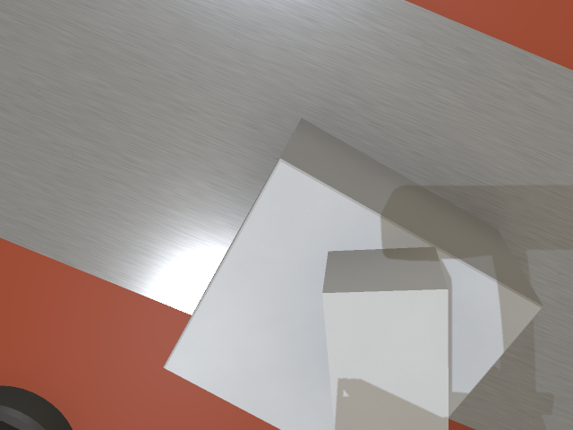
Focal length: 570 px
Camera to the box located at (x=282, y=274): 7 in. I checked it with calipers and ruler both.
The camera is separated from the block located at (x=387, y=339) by 6 in.
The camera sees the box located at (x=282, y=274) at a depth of 7 in.
